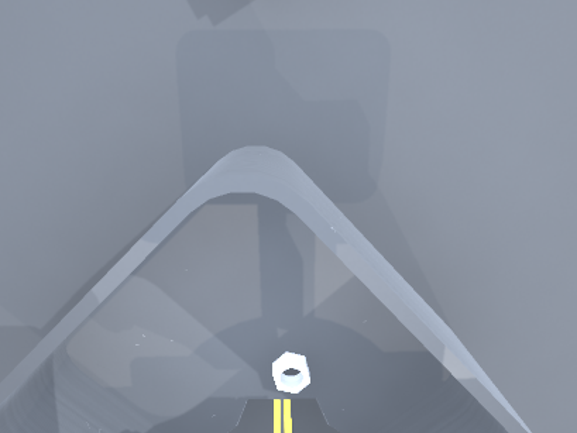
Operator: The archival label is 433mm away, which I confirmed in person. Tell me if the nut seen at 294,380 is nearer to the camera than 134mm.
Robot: Yes
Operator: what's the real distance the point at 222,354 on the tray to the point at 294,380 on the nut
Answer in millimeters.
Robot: About 22mm
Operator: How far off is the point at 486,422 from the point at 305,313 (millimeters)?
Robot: About 51mm
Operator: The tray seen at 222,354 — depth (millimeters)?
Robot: About 112mm
